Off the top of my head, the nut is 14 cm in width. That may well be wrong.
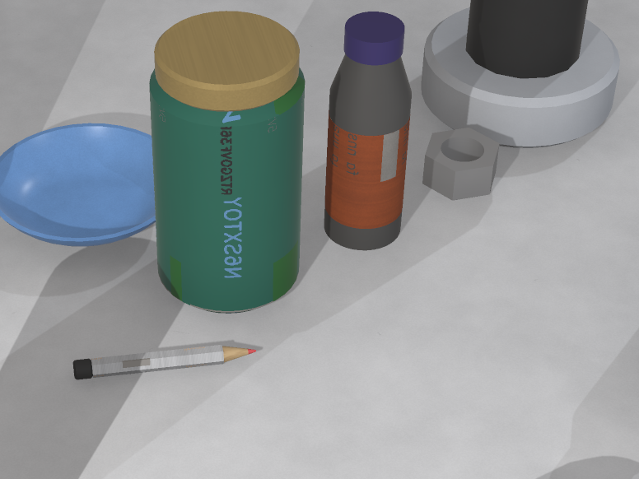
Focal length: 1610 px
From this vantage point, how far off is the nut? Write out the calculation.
Actual size ≈ 4.0 cm
Edge pixels: (425, 159), (496, 168)
Size in the image = sqrt((496 - 425)^2 + (168 - 159)^2) = 72 px
Depth = focal length * actual size / size in the image = 1610 * 4.0 / 72 = 89.4 cm
